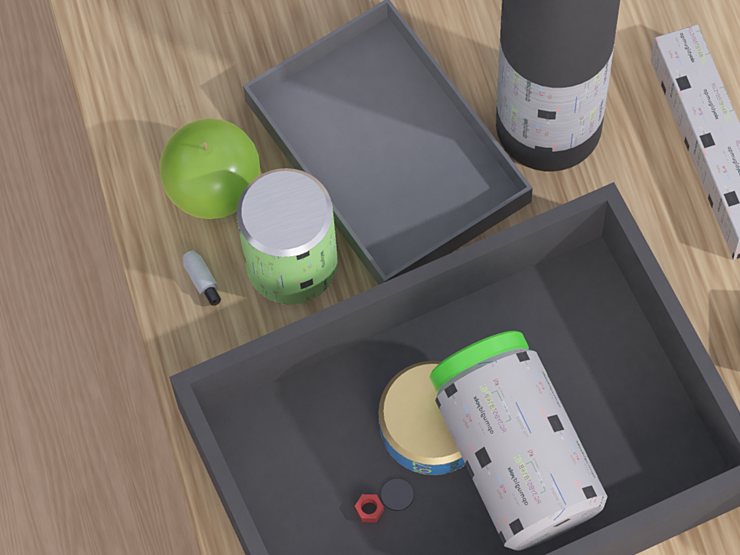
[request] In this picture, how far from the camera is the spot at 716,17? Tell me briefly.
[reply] Roughly 2.14 m from the viewpoint.
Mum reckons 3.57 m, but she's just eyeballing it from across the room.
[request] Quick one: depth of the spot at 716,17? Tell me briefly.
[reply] Estimated at 2.14 m.
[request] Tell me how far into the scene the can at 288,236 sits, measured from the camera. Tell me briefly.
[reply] That's 1.96 m.
